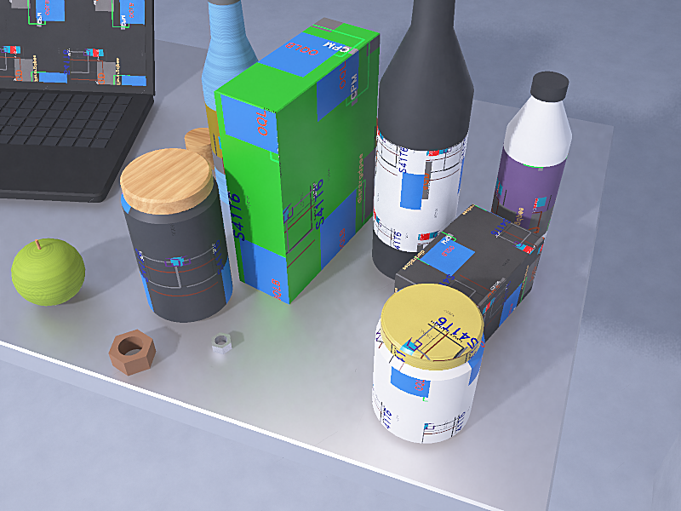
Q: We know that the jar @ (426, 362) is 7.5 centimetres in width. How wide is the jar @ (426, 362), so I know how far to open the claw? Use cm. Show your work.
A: Real size = 7.5 cm (your figure)
Answer: 7.5 cm
